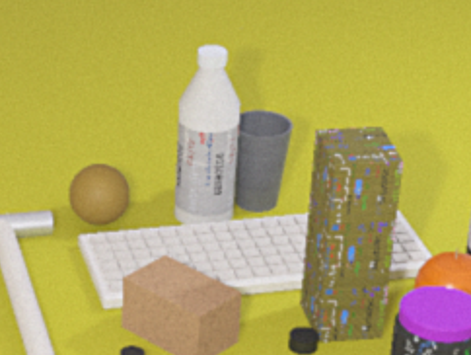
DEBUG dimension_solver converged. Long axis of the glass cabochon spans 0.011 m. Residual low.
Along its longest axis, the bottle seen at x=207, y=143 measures 0.2 m.
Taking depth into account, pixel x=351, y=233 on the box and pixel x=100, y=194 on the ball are 0.3 m apart.
